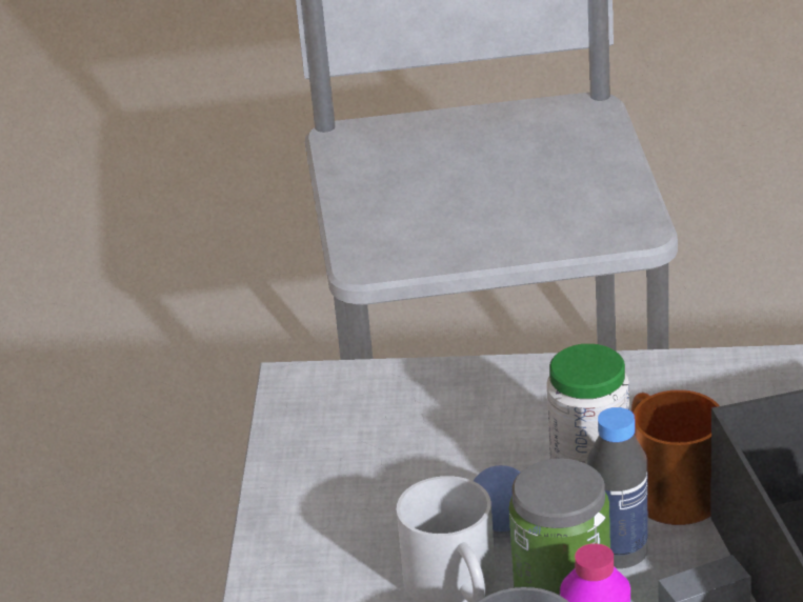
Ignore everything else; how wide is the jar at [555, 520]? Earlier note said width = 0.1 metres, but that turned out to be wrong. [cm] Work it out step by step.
Depth ~ 183.4 cm
Opposite edges: (511, 528), (608, 525)
Apparent span = sqrt((608 - 511)**2 + (528 - 525)**2) = 97 px
Focal length ~ 2290 px
True span = depth * apparent span / focal length = 183.4 * 97 / 2290 = 7.8 cm
